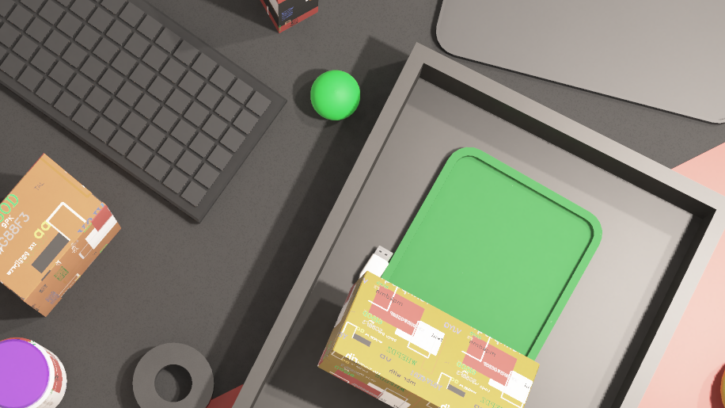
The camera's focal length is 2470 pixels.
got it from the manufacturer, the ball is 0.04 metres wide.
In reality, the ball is 0.04 metres wide.
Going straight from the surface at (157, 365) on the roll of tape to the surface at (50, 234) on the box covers 0.18 metres.
